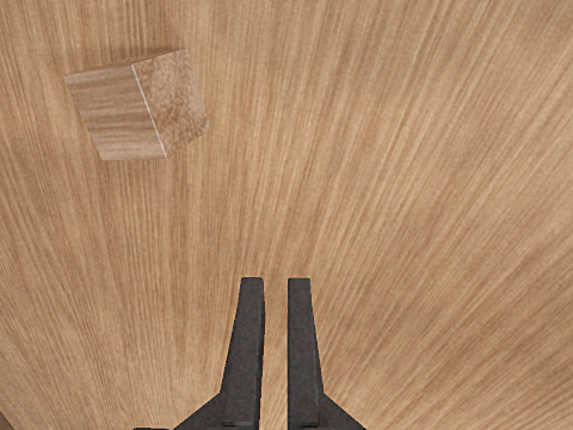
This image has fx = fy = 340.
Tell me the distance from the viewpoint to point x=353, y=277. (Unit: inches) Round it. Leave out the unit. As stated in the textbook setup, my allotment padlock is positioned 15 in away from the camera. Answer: 8
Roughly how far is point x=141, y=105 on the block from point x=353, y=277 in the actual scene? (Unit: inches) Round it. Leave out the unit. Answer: 6
